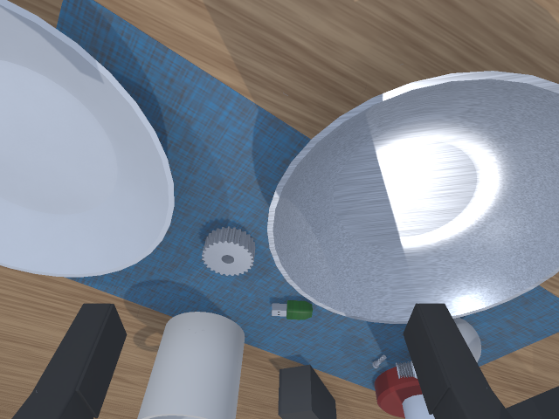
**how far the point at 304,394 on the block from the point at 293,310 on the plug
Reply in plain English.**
In the real scene, the point at 304,394 on the block and the point at 293,310 on the plug are separated by 11.3 cm, point to point.

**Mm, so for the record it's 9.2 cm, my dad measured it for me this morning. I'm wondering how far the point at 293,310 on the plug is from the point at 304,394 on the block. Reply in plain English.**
From the point at 304,394 on the block to the point at 293,310 on the plug it is 9.2 cm.

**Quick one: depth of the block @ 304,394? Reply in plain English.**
In camera coordinates, the block @ 304,394 has a depth of 27.7 cm.

